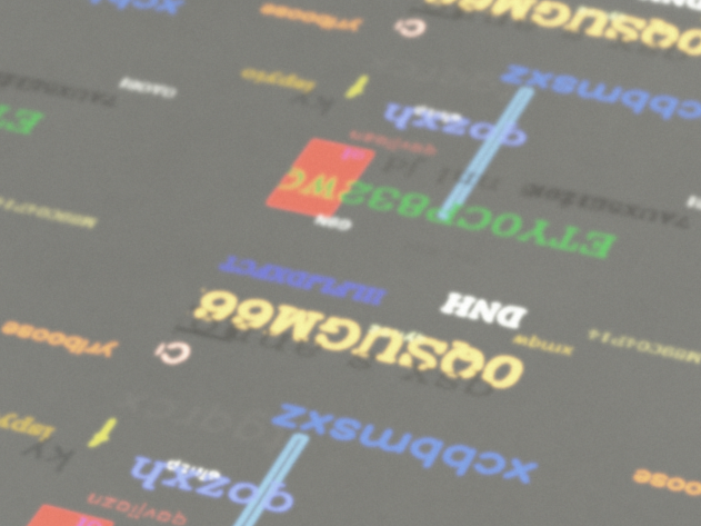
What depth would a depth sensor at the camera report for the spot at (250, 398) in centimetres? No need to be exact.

34 cm

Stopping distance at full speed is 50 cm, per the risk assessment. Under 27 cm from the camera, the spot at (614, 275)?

no

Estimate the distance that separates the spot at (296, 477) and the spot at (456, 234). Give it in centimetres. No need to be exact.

5 cm

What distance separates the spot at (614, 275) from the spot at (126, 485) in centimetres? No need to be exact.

6 cm

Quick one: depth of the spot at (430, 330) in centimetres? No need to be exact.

35 cm

